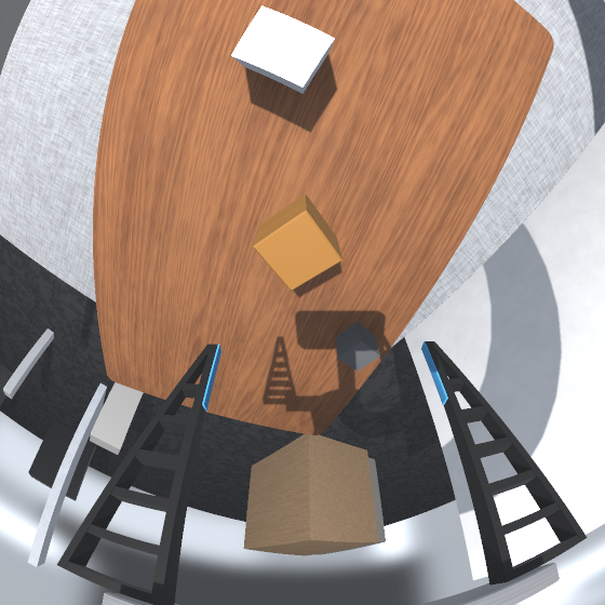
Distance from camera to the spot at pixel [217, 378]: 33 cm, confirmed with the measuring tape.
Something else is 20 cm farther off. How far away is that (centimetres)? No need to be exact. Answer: That comes to 53 cm.
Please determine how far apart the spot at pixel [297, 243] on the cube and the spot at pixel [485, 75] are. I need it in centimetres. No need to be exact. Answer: The direct distance between the spot at pixel [297, 243] on the cube and the spot at pixel [485, 75] works out to 20 cm.
